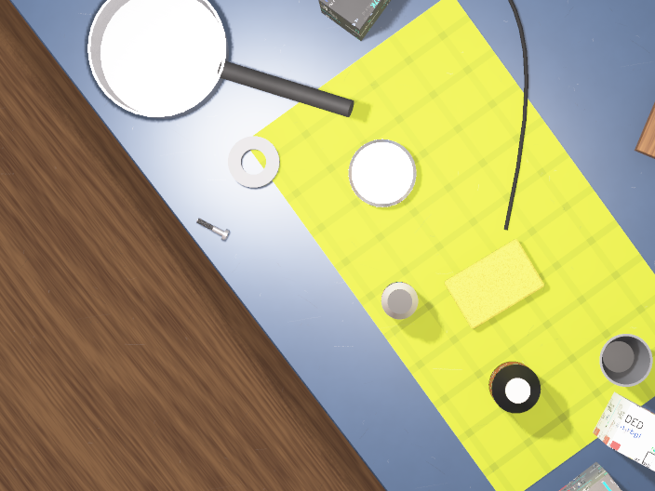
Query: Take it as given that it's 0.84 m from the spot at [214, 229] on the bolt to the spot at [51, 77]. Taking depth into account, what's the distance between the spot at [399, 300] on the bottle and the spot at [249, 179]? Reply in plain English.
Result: From the spot at [399, 300] on the bottle to the spot at [249, 179] it is 0.27 m.
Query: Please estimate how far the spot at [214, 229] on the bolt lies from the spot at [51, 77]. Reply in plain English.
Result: A straight line from the spot at [214, 229] on the bolt to the spot at [51, 77] would be 0.84 m long.
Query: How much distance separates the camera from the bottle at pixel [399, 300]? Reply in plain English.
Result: The z-distance from the camera to the bottle at pixel [399, 300] is 3.08 m.
